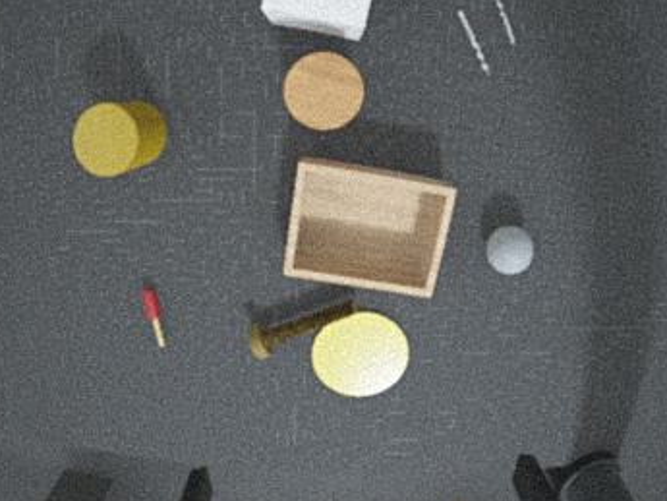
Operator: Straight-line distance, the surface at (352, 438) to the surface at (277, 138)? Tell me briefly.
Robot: About 30.5 cm apart.
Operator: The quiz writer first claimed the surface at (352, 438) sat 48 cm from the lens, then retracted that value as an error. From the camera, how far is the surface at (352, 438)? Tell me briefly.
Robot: About 45.6 cm from the camera.
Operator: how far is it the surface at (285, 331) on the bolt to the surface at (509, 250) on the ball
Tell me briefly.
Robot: I get 19.9 cm.
